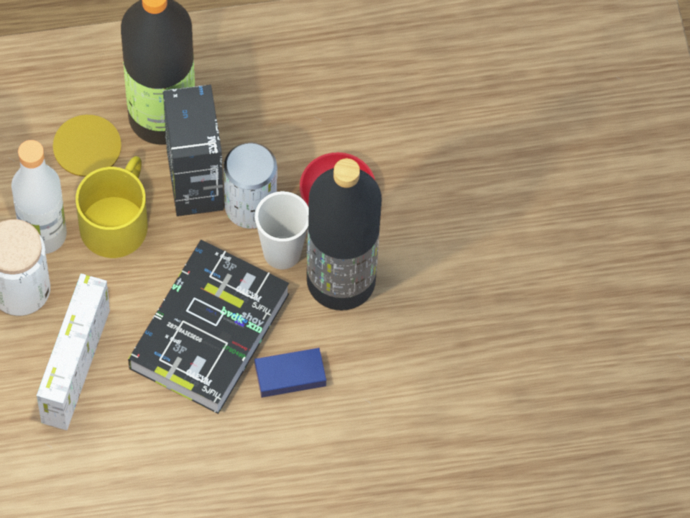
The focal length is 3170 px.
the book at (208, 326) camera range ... 3.95 m
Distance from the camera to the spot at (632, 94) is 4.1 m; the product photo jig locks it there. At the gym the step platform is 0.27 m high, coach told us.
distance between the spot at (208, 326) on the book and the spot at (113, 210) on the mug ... 0.21 m
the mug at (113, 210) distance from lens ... 4.01 m
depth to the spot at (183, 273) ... 3.94 m
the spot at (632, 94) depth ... 4.1 m
